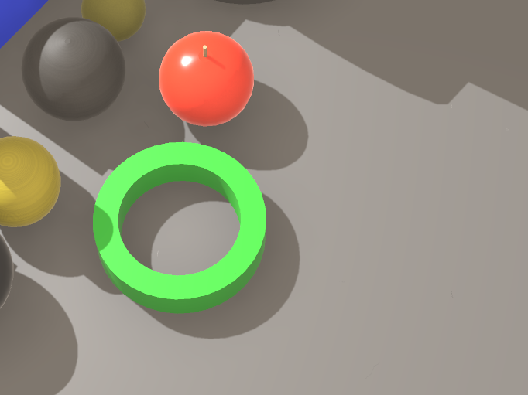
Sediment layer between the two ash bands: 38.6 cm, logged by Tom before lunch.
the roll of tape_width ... 10.6 cm
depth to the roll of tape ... 85.7 cm
